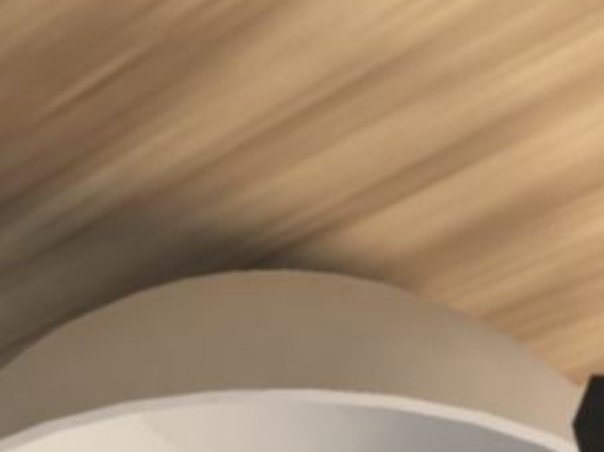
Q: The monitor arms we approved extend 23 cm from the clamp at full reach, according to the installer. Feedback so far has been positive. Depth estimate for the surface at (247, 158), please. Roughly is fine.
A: 21 cm.
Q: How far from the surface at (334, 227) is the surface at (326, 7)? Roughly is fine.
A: 5 cm.
